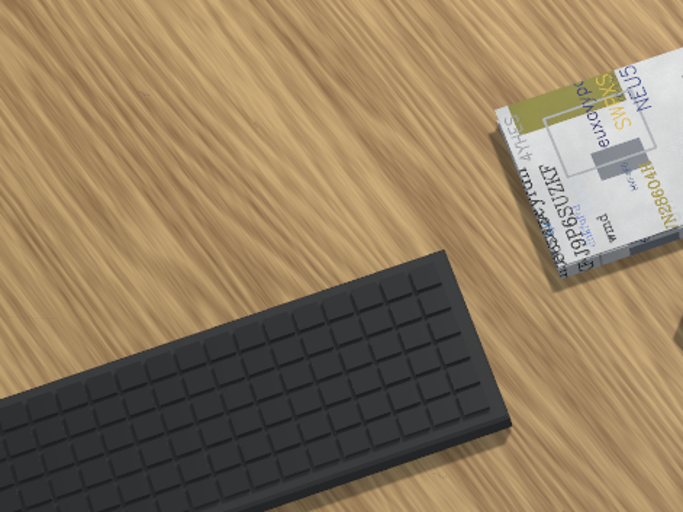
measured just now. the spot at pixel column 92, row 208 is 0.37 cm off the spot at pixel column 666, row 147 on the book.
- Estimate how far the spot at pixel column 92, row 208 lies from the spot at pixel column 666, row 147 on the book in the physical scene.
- 0.37 cm can't be right. It looks like about 0.37m.
